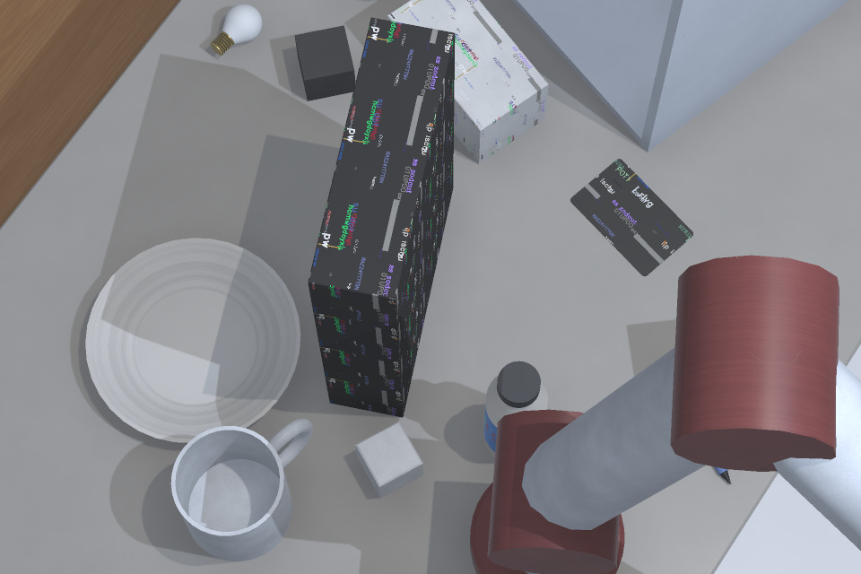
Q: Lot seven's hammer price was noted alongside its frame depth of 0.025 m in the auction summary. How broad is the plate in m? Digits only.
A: 0.16
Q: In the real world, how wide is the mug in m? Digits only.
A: 0.09
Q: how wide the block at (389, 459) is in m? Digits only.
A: 0.04
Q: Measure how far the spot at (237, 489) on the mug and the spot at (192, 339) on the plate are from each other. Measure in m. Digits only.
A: 0.12
